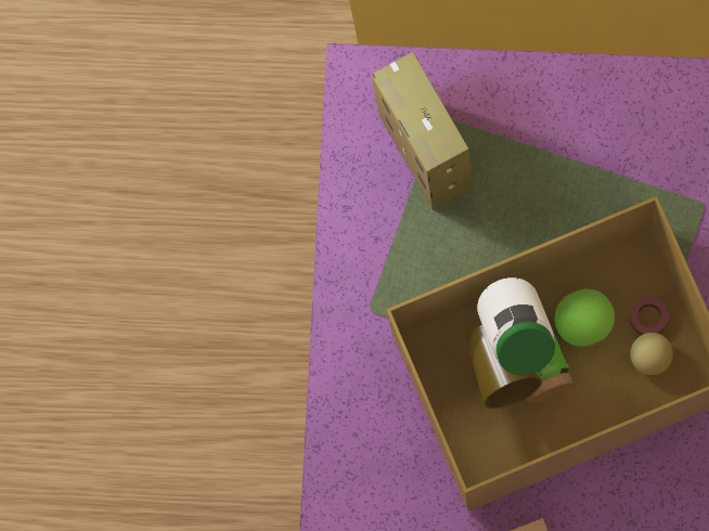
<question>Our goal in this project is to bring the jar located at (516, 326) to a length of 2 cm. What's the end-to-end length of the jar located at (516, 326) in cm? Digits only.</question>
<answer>13</answer>
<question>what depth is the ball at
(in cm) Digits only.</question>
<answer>422</answer>
